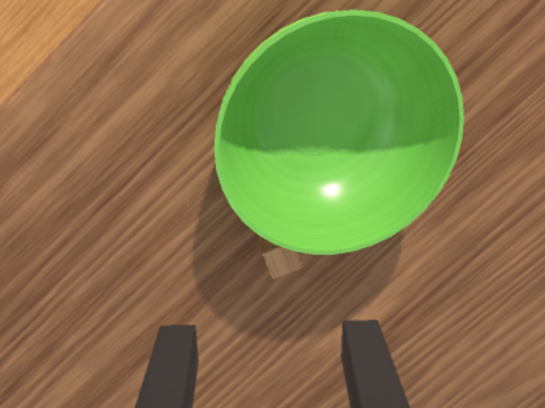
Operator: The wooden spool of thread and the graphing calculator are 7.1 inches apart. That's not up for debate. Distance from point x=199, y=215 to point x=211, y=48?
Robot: 4.8 inches
